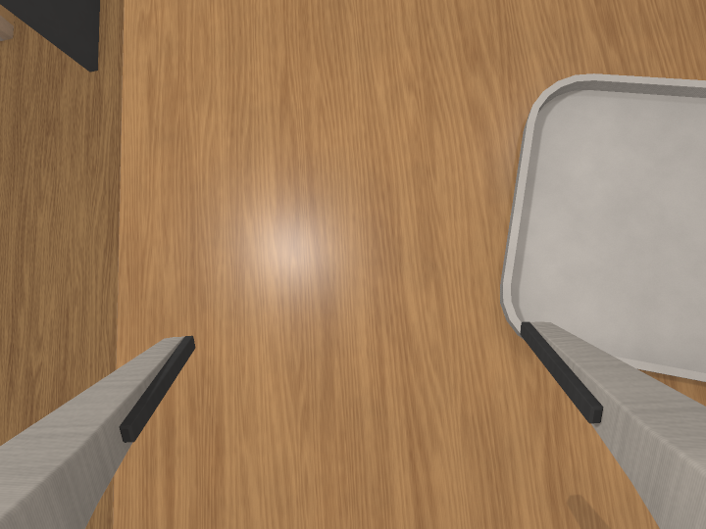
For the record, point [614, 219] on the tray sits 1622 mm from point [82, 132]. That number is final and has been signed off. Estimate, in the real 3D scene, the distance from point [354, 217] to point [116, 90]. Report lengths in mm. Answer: 1429 mm.
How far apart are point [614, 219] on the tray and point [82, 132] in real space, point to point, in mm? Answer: 1622 mm.
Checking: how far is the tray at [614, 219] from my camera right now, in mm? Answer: 363 mm.
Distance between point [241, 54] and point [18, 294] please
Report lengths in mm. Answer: 1389 mm.
